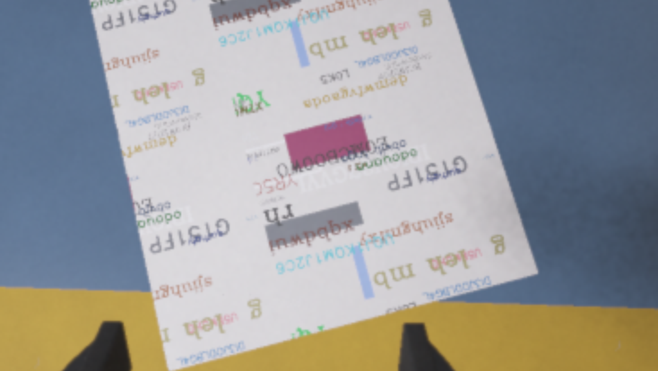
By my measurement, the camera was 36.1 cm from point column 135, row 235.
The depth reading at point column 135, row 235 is 36.1 cm.
